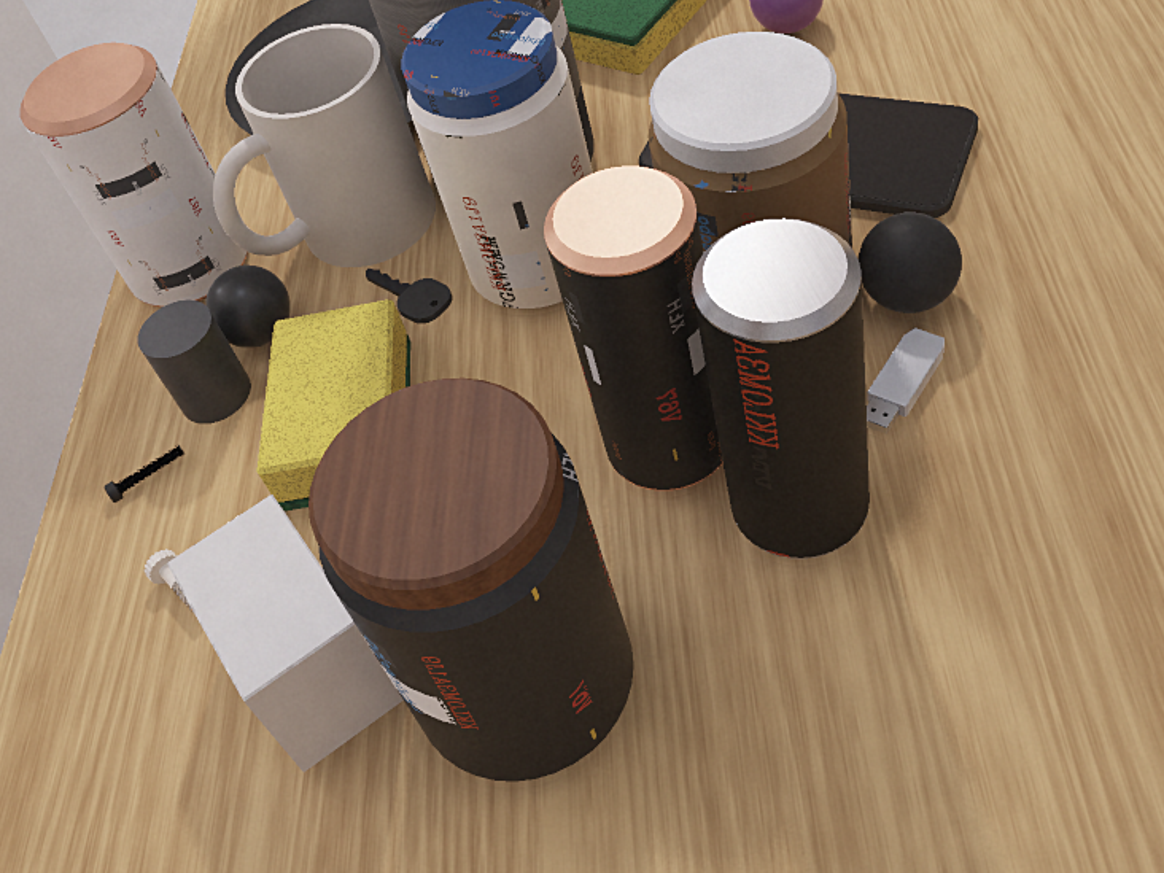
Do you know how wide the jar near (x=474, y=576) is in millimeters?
77
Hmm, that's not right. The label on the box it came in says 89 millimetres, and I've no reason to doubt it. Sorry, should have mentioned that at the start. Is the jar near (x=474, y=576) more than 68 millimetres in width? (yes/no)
Yes
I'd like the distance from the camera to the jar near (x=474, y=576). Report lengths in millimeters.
409
